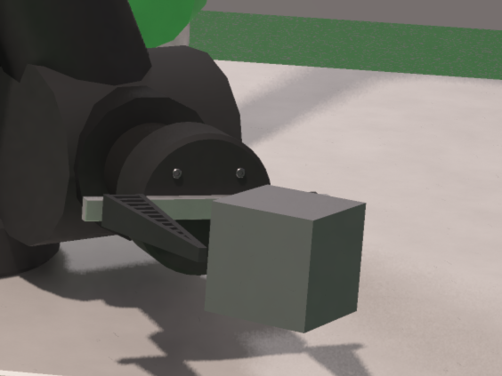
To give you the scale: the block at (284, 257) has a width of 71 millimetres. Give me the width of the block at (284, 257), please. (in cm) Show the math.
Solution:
Physical span = 7.1 cm (given)
No estimate is needed, so the answer is 7.1 cm.
